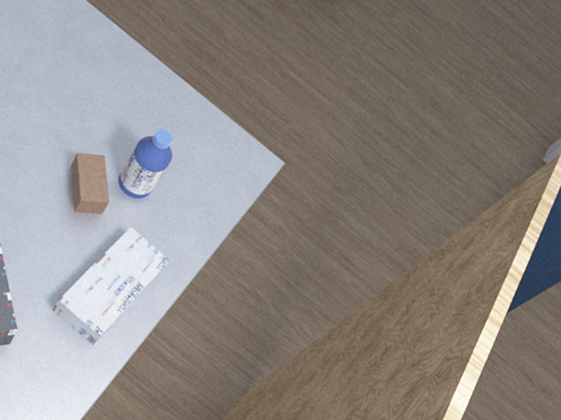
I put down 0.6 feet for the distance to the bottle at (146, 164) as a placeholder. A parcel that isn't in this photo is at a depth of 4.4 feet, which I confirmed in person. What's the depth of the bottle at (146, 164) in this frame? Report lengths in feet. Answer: 4.7 feet
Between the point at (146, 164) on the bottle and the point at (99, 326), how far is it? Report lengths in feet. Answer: 0.9 feet
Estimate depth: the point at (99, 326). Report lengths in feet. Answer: 4.3 feet
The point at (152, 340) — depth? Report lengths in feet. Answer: 7.9 feet
